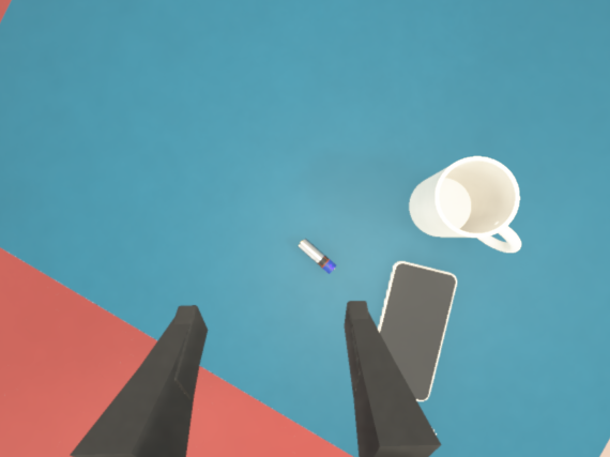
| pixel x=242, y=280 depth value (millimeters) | 378 |
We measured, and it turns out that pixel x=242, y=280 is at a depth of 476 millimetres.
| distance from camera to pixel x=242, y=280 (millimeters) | 476 |
